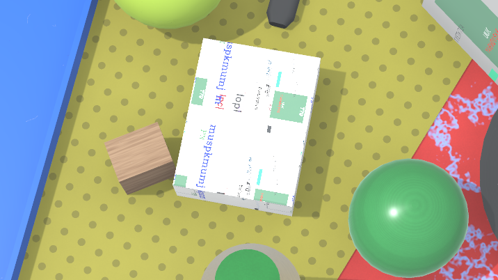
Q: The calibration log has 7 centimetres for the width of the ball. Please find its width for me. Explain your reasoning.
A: Real size ≈ 7.0 cm (as stated)
Answer: 7.0 cm
